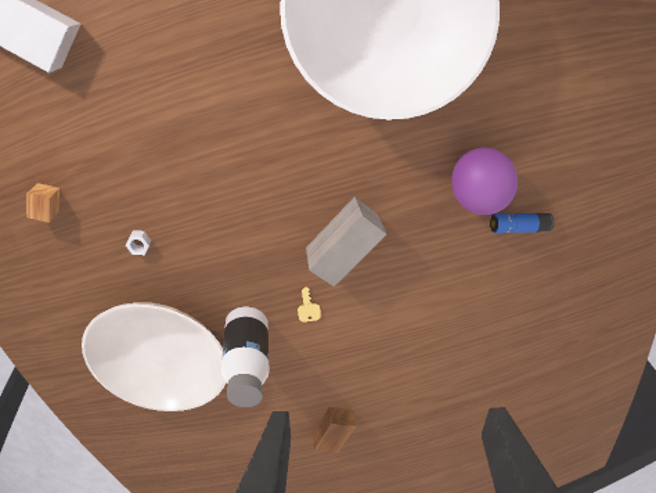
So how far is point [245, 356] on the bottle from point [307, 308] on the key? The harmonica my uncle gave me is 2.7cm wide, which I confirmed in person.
around 9cm
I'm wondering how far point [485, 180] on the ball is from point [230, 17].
around 23cm
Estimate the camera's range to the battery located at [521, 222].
around 41cm
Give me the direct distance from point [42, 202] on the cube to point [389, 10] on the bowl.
around 32cm
